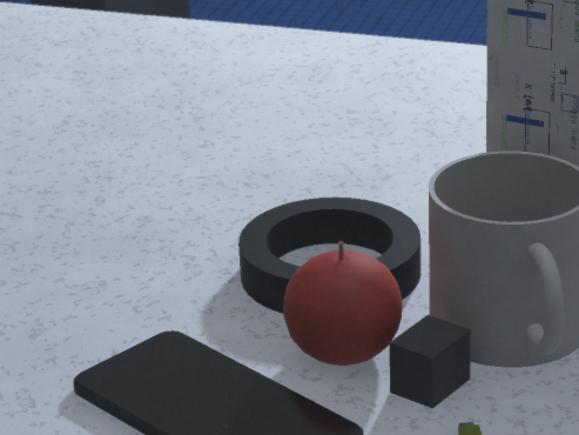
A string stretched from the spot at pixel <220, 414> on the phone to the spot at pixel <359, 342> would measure 0.085 m.
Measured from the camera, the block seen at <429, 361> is 1.006 m away.
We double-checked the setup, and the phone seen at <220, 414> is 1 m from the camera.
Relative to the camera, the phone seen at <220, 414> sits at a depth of 1 m.
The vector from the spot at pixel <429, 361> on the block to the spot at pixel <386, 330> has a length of 0.04 m.
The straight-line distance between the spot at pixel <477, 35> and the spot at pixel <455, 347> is 2.771 m.
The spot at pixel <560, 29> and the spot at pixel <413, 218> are 0.201 m apart.
